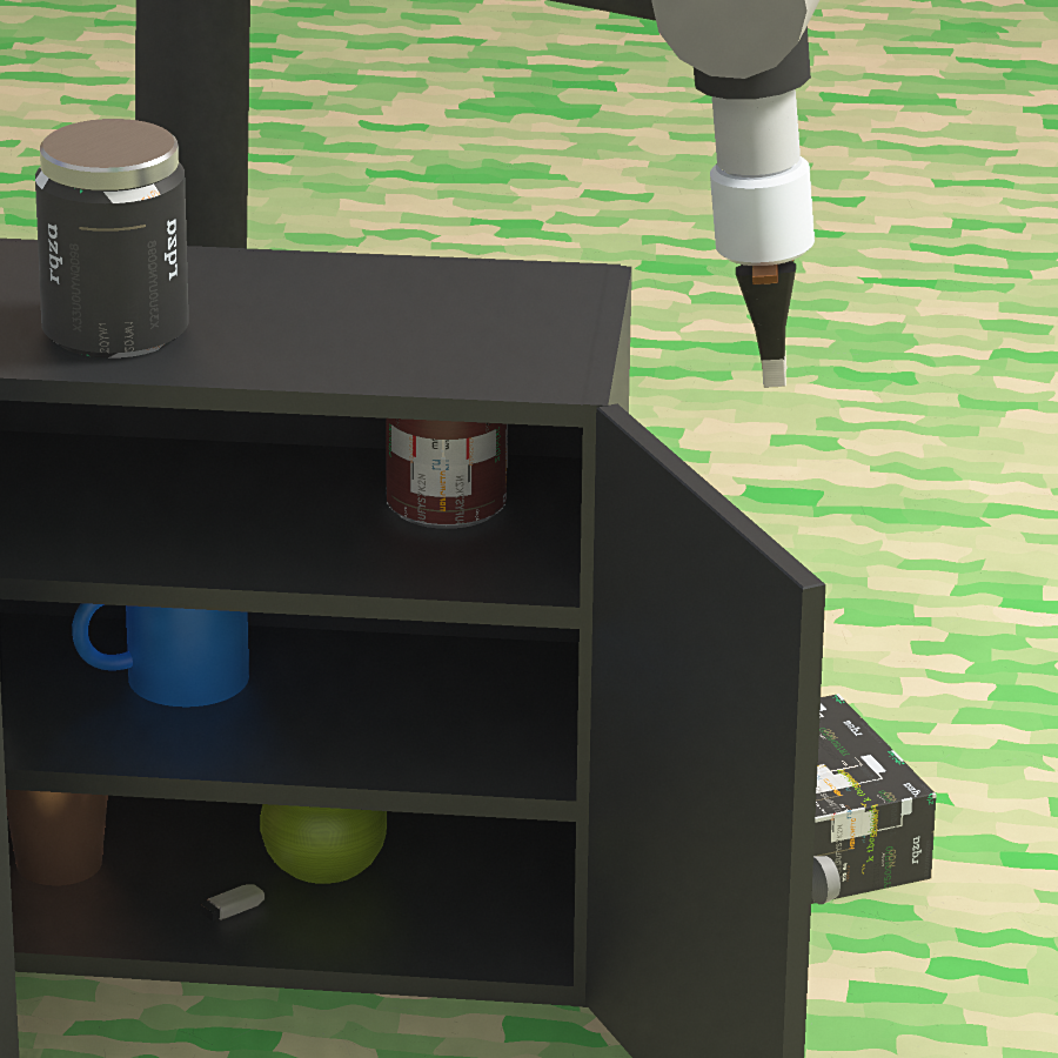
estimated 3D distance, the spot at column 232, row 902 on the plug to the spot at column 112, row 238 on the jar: 0.47 meters
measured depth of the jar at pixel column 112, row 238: 2.55 meters
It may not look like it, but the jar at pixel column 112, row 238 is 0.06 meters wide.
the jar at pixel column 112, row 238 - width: 0.06 meters
